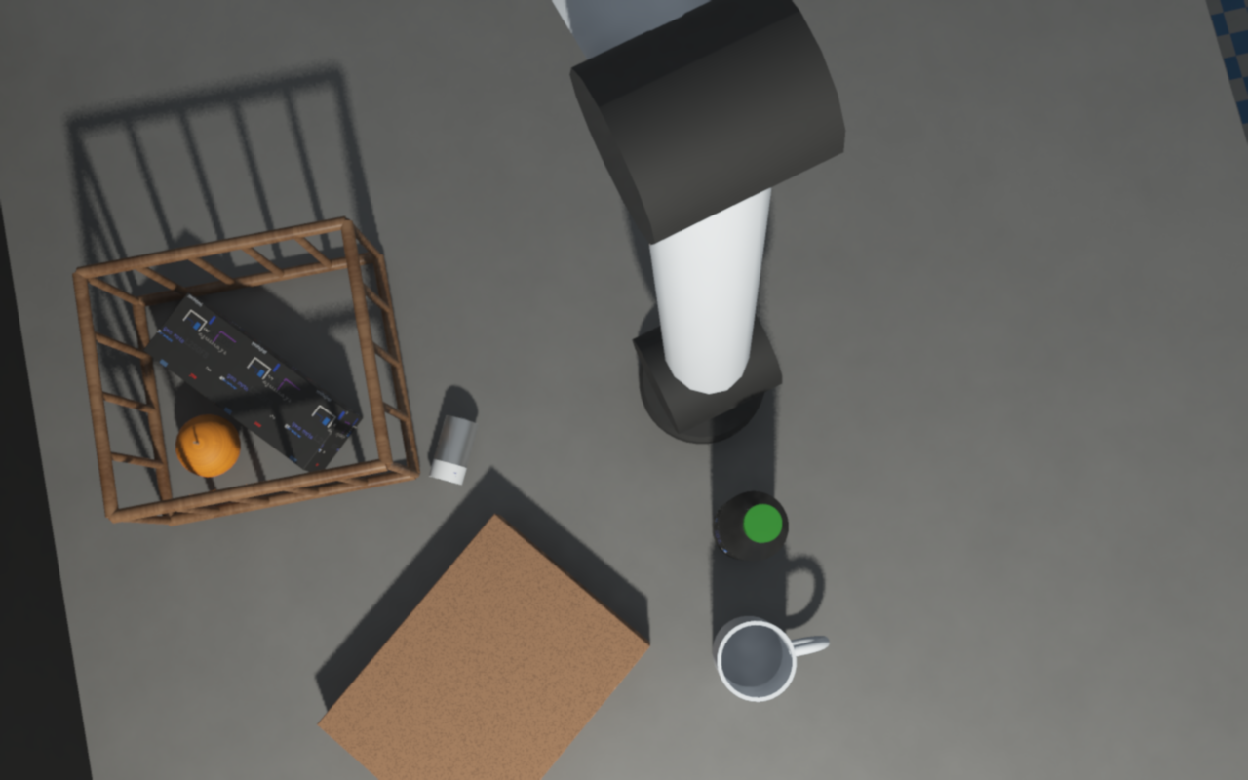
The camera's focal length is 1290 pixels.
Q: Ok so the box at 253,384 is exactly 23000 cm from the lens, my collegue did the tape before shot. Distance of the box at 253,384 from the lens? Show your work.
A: 23000 cm can't be right, so I'll go by the picture.
Real size ≈ 7.1 cm
Opposite edges: (230, 415), (275, 354)
Apparent size = √((275 − 230)² + (415 − 354)²) = 76 px
Depth = focal length × real size / apparent size = 1290 × 7.1 / 76 = 120.5 cm
